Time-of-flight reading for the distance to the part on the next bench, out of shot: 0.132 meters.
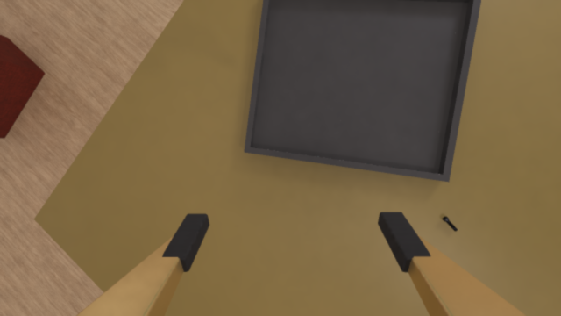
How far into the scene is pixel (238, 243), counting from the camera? 0.312 meters.
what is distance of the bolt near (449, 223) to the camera 0.264 meters.
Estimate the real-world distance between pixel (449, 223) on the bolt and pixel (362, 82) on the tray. 0.192 meters.
